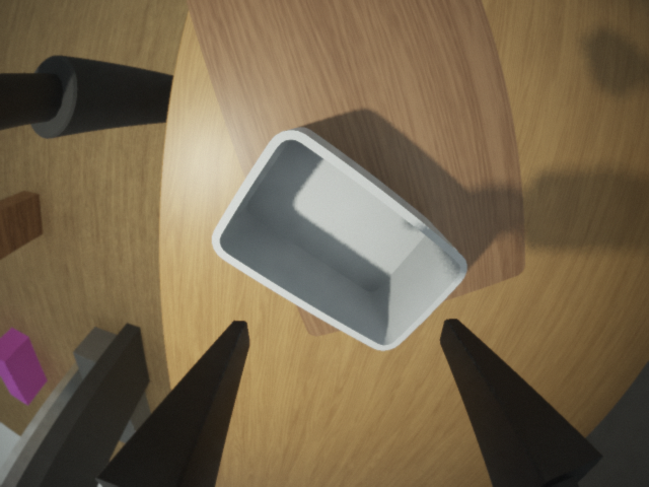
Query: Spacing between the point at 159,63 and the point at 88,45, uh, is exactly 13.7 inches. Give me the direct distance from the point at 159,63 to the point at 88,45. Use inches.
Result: Based on your figure, 13.7 inches.
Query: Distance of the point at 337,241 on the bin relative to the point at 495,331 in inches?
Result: Straight line: 7.6 inches.
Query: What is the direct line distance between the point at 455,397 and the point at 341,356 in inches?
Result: 6.4 inches
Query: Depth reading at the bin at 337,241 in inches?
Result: 9.3 inches.
